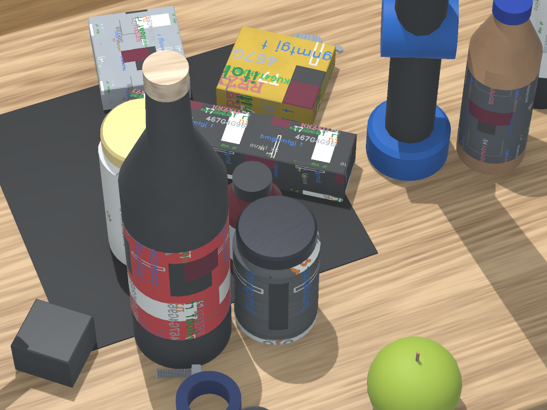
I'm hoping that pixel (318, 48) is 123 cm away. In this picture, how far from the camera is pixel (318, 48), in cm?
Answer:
Maybe 156 cm.
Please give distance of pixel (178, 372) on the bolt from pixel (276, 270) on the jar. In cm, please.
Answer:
I get 12 cm.
